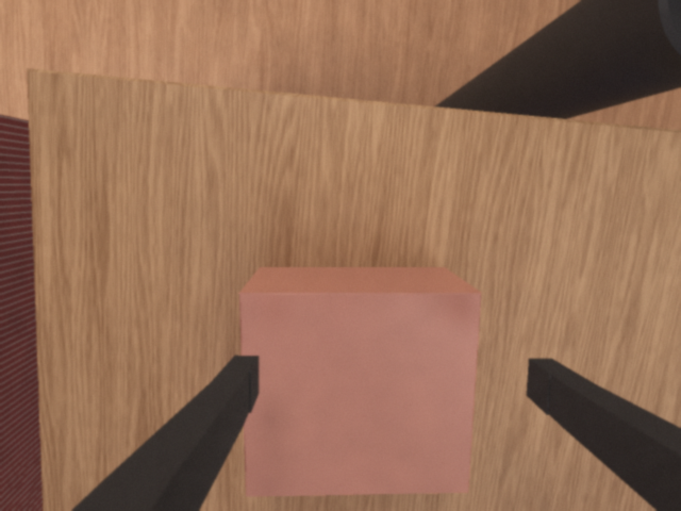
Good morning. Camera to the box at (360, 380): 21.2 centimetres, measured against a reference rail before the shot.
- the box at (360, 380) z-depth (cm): 21.2
